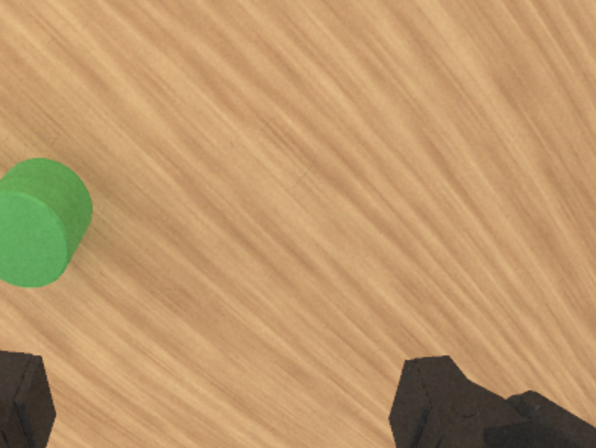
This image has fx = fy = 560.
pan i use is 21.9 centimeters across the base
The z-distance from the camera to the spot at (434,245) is 19.4 centimeters.
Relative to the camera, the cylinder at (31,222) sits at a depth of 14.7 centimeters.
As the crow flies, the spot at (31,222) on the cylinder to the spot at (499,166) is 14.9 centimeters.
